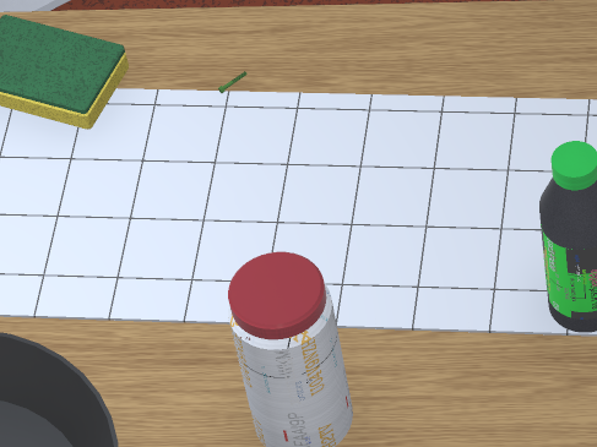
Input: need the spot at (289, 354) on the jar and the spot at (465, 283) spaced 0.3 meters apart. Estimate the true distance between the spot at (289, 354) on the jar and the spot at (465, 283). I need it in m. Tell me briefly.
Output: Estimated: 0.21 meters.
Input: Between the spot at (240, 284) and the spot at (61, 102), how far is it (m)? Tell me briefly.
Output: Roughly 0.33 meters.
